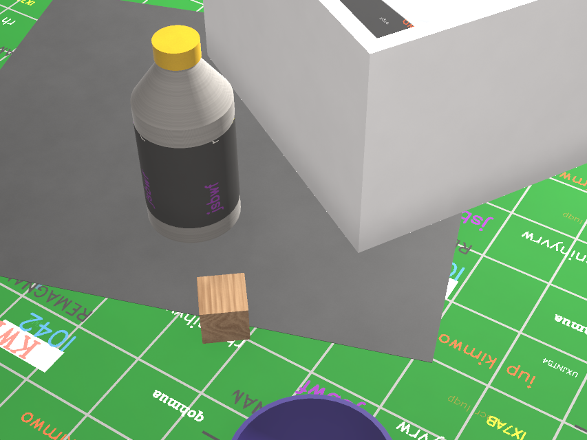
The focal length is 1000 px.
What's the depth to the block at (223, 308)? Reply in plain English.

Close to 25 inches.

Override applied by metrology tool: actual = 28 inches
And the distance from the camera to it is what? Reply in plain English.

It's 28 inches, as stated.

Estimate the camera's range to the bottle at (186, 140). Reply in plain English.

It's 29 inches away.

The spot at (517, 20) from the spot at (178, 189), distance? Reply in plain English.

Straight line: 11 inches.

